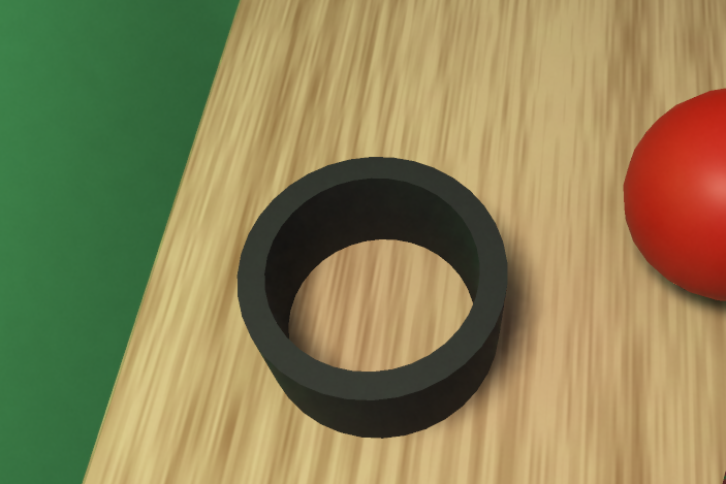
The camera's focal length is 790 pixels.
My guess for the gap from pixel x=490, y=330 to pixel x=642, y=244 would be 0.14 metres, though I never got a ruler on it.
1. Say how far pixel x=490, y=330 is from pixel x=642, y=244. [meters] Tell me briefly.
About 0.073 metres, straight-line.
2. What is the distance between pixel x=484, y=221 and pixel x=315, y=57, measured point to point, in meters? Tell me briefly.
Straight line: 0.152 metres.
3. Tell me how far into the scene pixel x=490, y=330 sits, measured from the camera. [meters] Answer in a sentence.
The depth is 0.263 metres.
